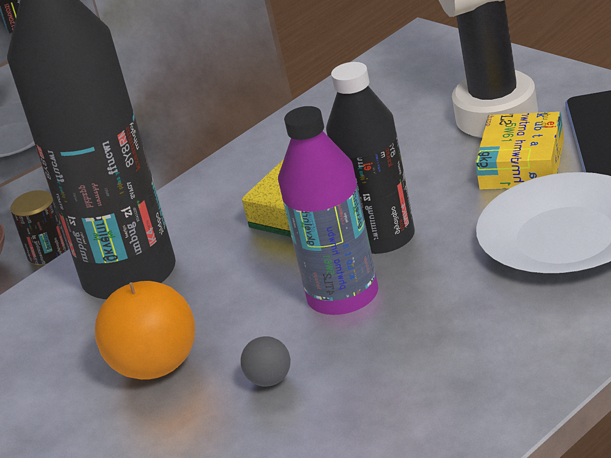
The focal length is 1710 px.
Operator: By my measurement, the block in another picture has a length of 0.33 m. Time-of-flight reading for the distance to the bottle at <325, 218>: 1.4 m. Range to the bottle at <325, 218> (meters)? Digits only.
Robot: 1.4
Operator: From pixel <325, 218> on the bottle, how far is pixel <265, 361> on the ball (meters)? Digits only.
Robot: 0.13
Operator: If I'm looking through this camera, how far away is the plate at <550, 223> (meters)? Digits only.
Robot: 1.5
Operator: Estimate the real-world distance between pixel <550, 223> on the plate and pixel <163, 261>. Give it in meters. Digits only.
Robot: 0.35
